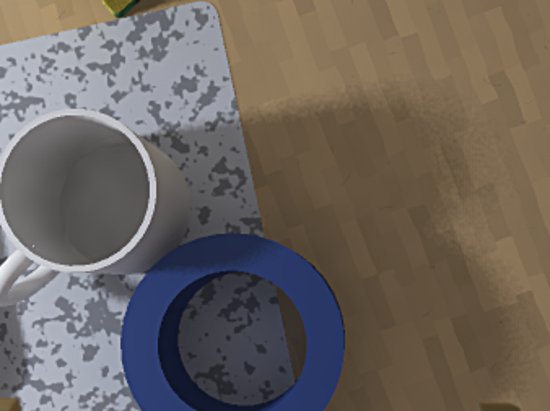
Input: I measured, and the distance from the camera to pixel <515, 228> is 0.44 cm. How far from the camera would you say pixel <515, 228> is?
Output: About 0.439 meters, going by the photo. Is 0.44 cm a typo?
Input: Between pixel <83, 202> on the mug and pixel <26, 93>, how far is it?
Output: about 0.071 meters
